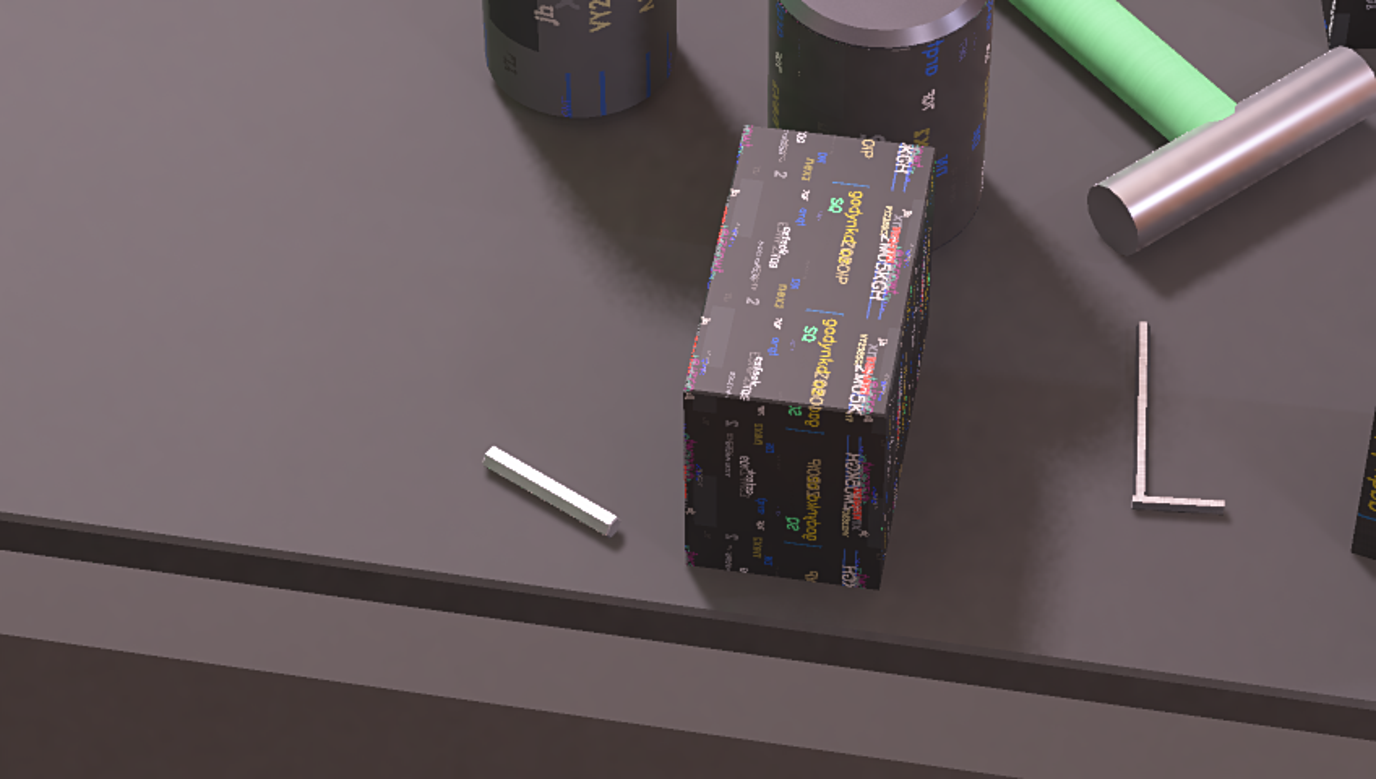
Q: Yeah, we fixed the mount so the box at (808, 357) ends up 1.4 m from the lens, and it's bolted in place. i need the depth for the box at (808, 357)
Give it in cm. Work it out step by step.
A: Distance from the camera = 140.0 cm (from the question)
No estimate is needed, so the answer is 140.0 cm.
